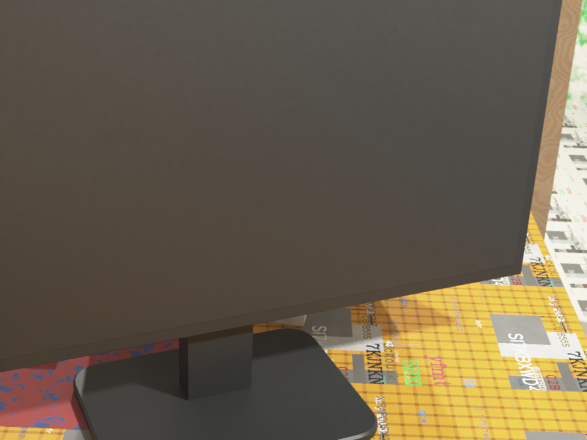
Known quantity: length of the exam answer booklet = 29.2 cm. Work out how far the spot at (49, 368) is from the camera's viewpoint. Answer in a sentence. The spot at (49, 368) sits about 91.3 cm away.
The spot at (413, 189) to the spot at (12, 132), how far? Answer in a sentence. That's roughly 32.2 cm.
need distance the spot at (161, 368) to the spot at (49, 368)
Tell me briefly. About 9.9 cm.
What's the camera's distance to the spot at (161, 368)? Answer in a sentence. The camera is 90.3 cm from the spot at (161, 368).
